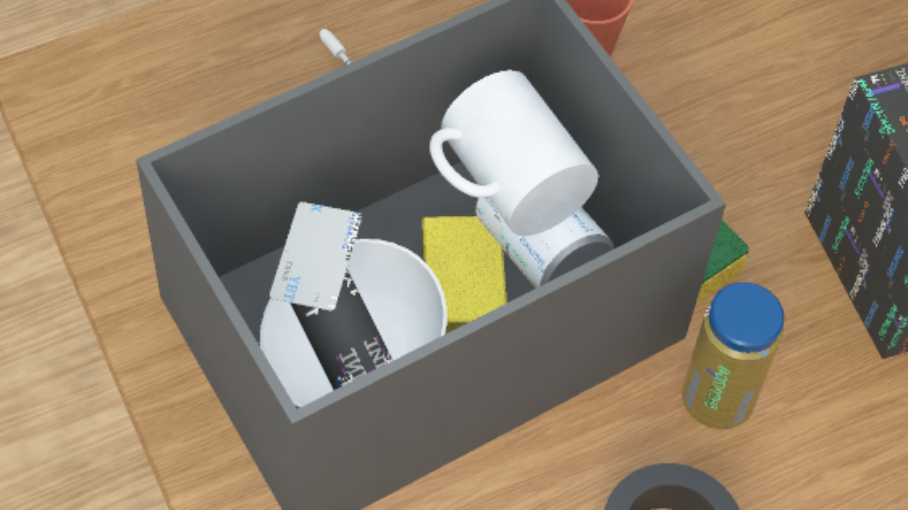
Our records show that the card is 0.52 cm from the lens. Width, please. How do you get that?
0.52 cm can't be right, so I'll go by the picture.
Depth ≈ 148.4 cm
Edge pixels: (285, 246), (345, 265)
Span in the image = √((345 − 285)² + (265 − 246)²) = 63 px
Focal length ≈ 1870 px
Actual span = depth × span in the image ÷ focal length = 148.4 × 63 ÷ 1870 = 5.0 cm
